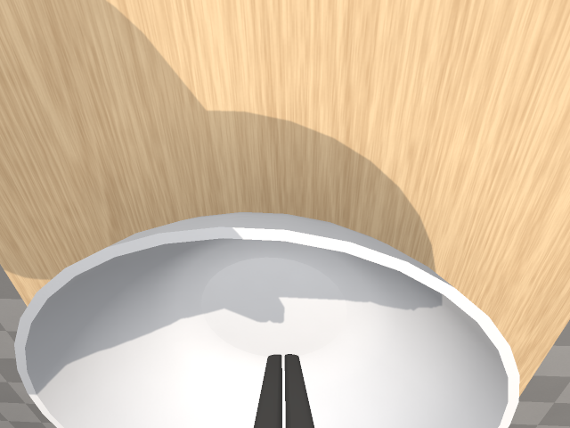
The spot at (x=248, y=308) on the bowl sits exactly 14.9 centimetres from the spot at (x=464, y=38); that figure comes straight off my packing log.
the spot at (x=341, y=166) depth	13.7 centimetres
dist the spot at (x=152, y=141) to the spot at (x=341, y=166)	7.7 centimetres
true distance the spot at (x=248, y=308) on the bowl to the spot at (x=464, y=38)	14.9 centimetres
